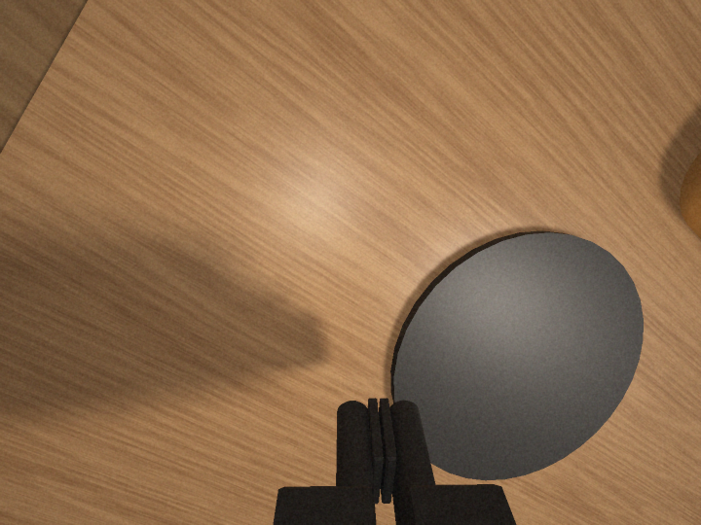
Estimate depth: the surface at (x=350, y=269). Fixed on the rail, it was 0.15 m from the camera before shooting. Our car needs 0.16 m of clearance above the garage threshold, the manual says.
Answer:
You said it's 0.15 m.
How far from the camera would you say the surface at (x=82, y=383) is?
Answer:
The depth is 0.142 m.
